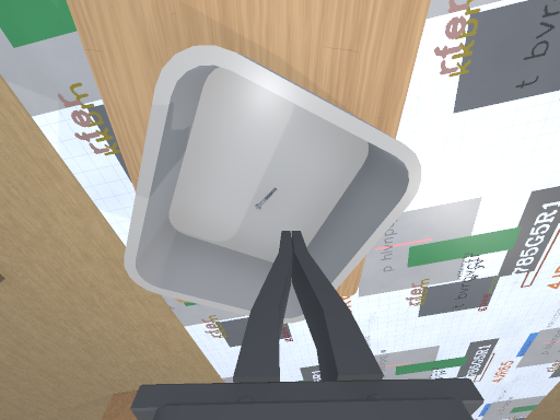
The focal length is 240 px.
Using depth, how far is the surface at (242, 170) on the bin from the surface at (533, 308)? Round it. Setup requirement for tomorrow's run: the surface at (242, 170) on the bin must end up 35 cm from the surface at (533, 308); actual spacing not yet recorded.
It's about 43 cm.
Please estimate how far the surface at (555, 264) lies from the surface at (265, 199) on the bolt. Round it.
~35 cm
